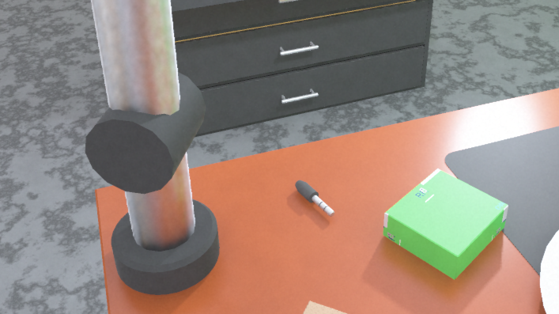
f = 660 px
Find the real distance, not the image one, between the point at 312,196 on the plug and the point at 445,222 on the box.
5.3 inches.
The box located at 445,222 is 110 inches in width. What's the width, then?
110 inches can't be right. It looks like about 3.3 inches.
